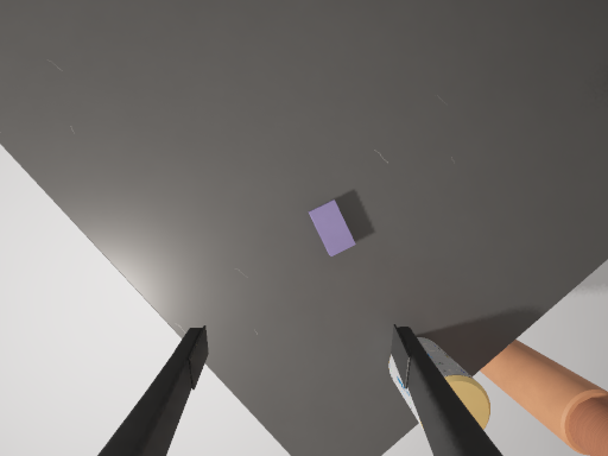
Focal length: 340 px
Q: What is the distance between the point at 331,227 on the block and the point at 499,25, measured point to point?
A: 13.2 inches
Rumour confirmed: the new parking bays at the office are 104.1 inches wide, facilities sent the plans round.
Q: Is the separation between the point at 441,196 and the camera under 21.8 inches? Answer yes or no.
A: Yes
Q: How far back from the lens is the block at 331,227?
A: 15.9 inches
